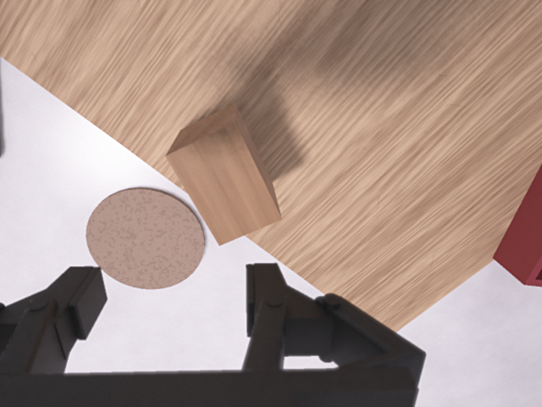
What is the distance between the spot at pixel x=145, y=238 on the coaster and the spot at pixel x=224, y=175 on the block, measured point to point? Straight line: 110 mm.
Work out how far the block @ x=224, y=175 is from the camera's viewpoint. Its depth is about 191 mm.
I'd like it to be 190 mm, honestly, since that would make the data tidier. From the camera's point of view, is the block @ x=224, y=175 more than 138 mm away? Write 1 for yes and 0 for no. 1
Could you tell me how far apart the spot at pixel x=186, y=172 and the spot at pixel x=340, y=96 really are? Close to 117 mm.
